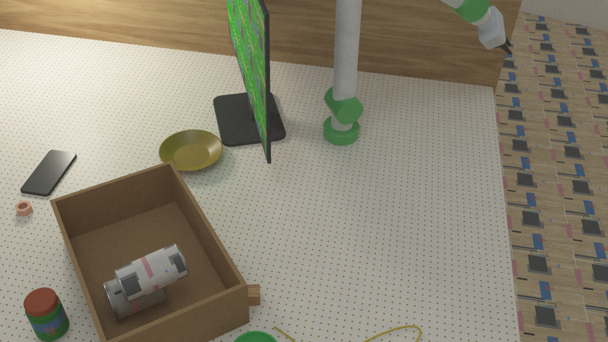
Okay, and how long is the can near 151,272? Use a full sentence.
The true length of the can near 151,272, not its pixel size, is 121 mm.
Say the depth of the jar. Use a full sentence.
The range from the camera to the jar is 1052 mm.
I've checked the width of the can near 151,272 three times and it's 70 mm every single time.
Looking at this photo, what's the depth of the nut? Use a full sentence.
The nut sits 1449 mm from the camera.
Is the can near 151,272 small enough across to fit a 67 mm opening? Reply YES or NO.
NO
